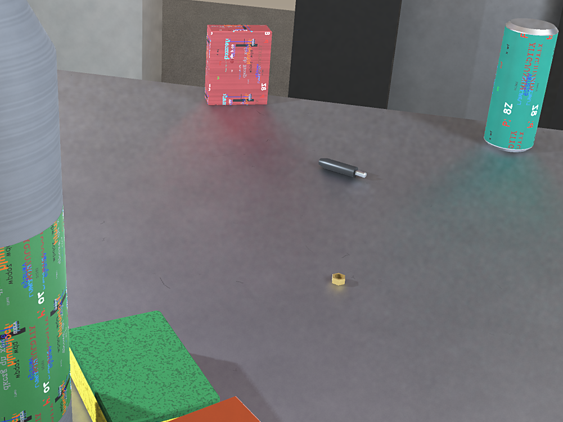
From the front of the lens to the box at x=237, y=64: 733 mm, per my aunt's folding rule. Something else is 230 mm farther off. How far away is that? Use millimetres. 963 mm
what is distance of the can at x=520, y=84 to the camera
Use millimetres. 670 mm
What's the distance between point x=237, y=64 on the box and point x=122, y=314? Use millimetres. 336 mm
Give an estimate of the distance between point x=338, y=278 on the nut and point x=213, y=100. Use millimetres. 296 mm
